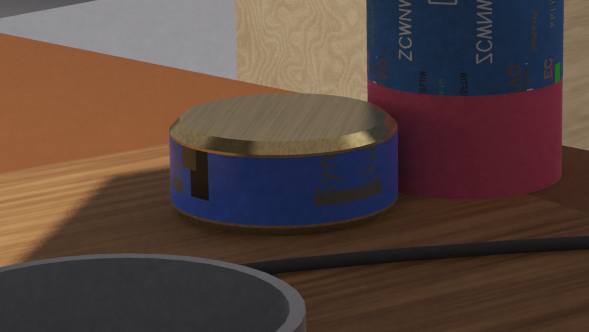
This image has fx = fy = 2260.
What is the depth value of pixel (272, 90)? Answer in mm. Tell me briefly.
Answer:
1043 mm from the camera.
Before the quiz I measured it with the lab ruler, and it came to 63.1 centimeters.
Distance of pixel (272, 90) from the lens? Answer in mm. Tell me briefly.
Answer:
It's 631 mm, as stated.
